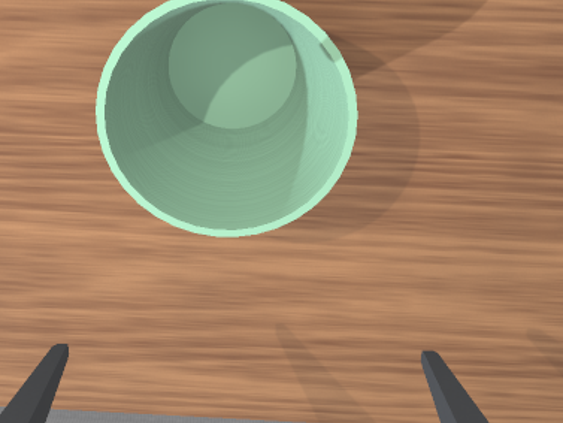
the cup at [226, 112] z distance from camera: 0.29 m
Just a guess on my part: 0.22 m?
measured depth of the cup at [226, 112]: 0.29 m
